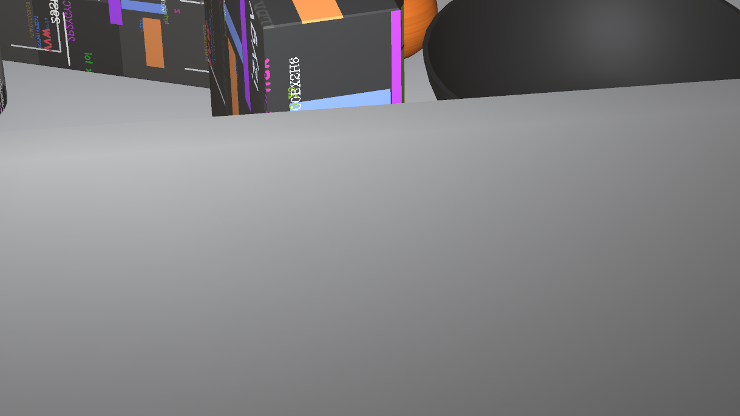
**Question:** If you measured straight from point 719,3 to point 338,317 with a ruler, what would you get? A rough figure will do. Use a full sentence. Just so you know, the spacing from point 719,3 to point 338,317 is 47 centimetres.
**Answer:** Point 719,3 and point 338,317 are 47 centimetres apart.

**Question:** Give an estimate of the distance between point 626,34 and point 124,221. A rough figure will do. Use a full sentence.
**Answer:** The vector from point 626,34 to point 124,221 has a length of 53 centimetres.

